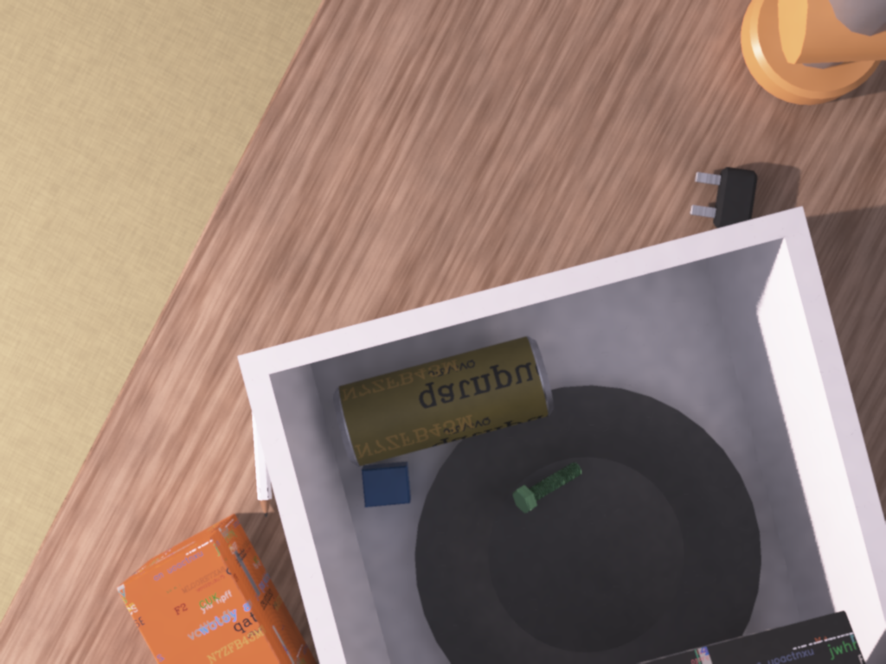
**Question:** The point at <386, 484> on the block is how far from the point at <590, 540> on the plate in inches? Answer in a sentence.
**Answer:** The vector from the point at <590, 540> on the plate to the point at <386, 484> on the block has a length of 5.6 inches.

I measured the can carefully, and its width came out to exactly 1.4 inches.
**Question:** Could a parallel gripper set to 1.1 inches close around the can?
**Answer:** No

